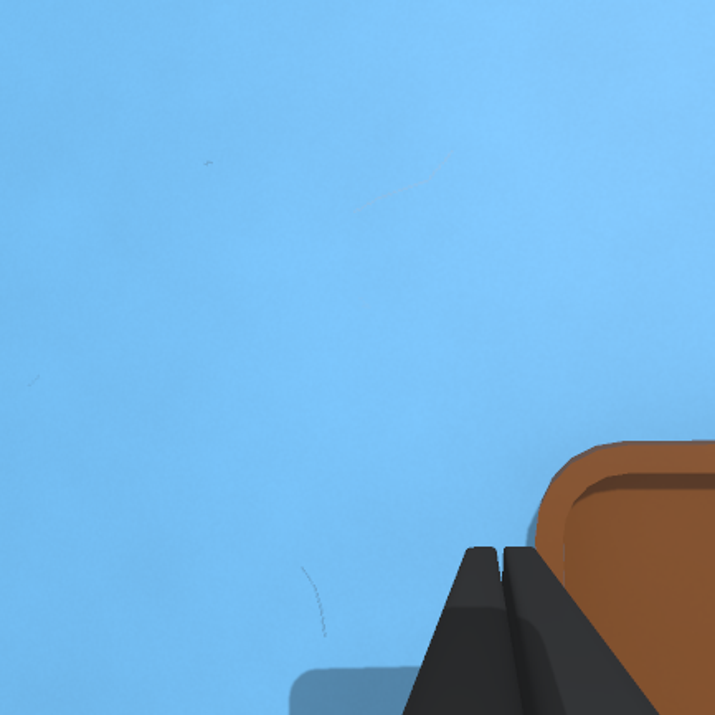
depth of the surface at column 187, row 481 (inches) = 6.3
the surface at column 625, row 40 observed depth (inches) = 5.7
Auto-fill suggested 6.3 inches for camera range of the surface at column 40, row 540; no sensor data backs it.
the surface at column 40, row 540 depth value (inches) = 6.6
